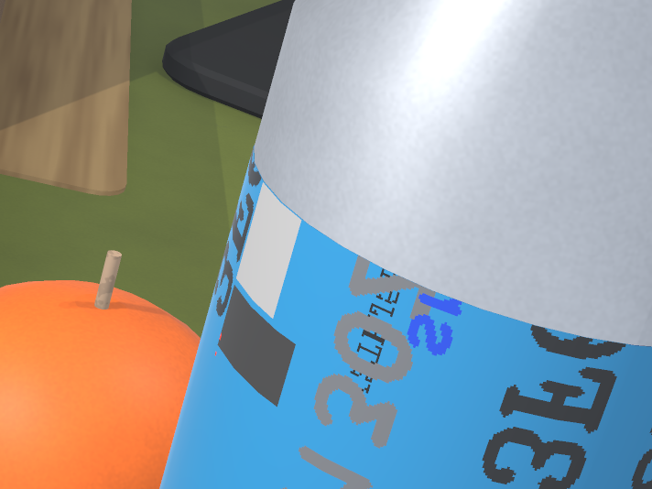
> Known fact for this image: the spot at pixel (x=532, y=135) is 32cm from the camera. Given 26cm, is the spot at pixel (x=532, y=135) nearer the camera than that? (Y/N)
N
